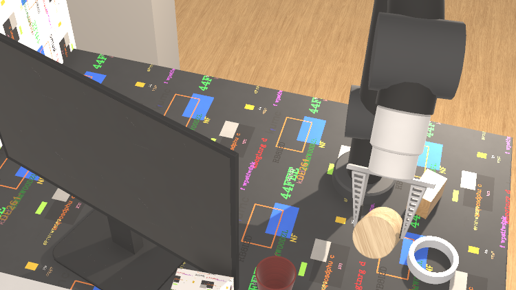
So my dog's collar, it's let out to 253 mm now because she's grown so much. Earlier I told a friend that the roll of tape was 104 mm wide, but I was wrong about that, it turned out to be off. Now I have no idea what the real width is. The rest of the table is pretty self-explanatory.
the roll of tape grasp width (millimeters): 93
